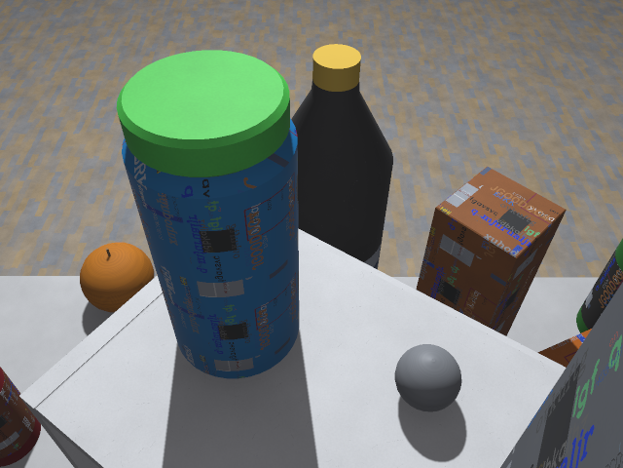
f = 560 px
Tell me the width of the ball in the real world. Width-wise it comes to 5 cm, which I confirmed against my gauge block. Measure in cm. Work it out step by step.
True span = 5.0 cm (from the question)
There's nothing to calculate: the width is 5.0 cm.
